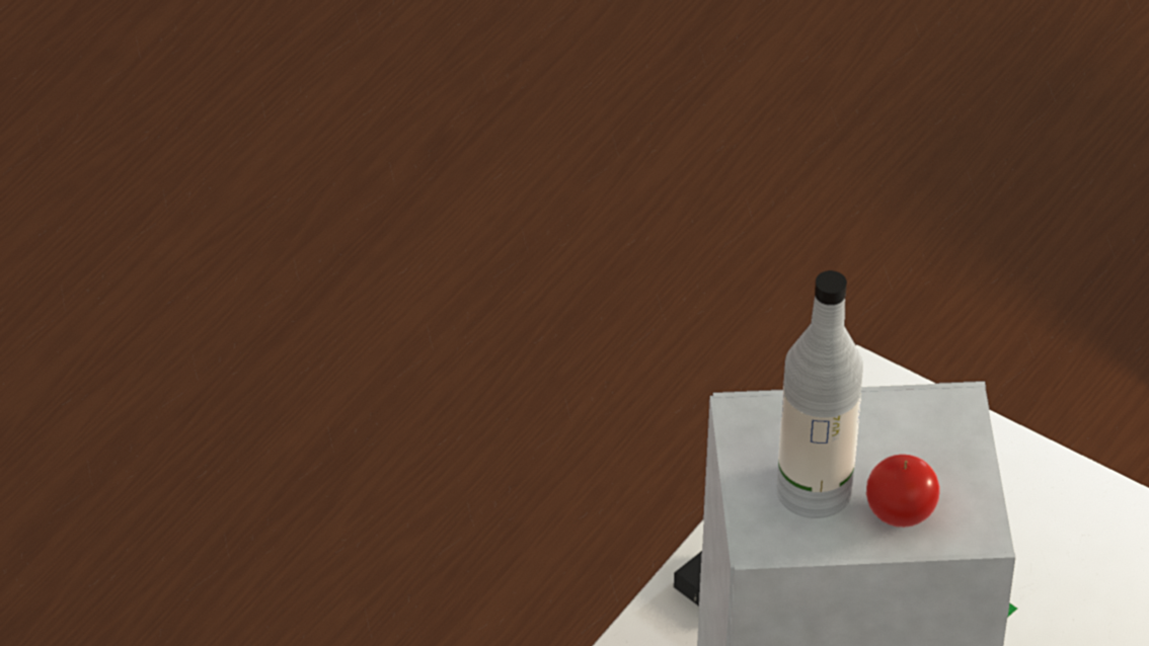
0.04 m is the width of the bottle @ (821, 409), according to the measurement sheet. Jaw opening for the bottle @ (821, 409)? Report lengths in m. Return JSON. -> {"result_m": 0.04}
